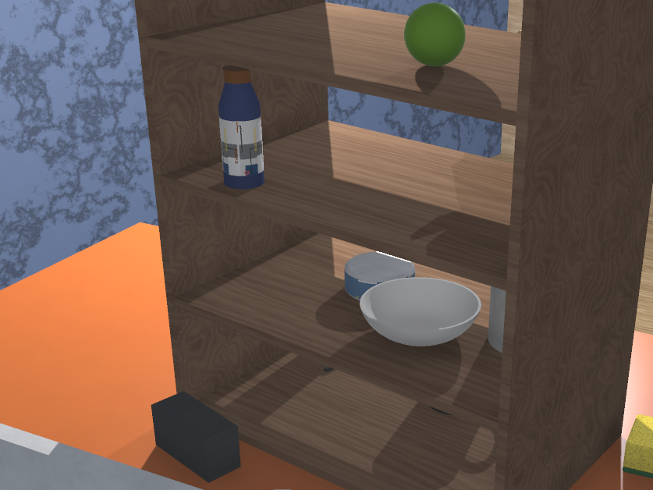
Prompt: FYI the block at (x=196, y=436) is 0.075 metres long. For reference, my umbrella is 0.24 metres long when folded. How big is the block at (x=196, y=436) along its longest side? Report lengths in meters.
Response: 0.075 metres

